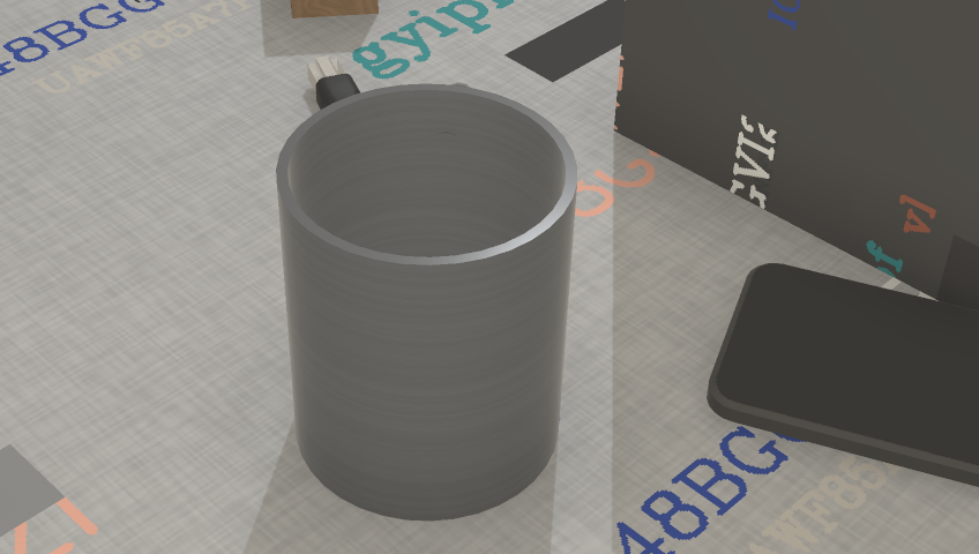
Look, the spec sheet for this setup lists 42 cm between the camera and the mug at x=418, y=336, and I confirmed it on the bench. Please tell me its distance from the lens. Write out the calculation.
Distance from the camera ≈ 42.0 cm, as given
There's nothing to calculate: the depth is 42.0 cm.
